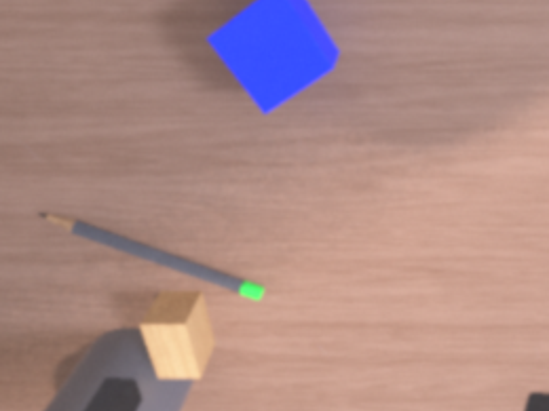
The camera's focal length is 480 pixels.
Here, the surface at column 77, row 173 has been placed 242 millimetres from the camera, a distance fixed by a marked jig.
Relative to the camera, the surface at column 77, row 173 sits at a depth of 242 millimetres.
